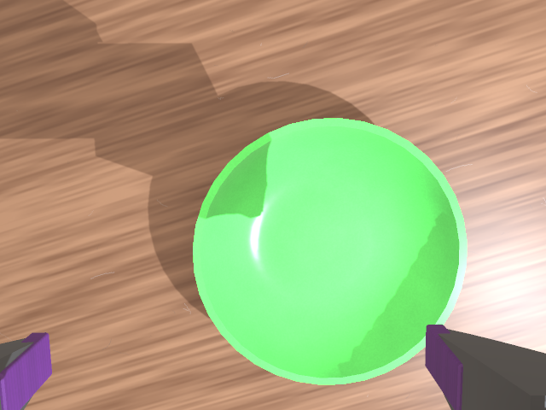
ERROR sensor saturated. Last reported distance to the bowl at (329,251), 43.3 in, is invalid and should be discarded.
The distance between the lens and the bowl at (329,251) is 8.6 in.
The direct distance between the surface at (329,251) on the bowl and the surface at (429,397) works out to 3.3 in.
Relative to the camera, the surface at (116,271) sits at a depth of 8.9 in.
